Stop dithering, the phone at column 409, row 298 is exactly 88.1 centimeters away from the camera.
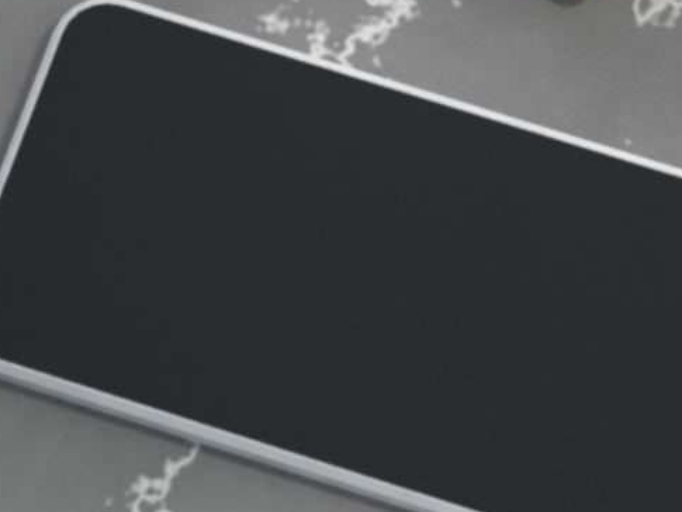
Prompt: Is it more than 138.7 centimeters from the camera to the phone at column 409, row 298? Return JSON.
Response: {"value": false}

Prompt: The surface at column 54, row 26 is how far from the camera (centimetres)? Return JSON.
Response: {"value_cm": 91.6}

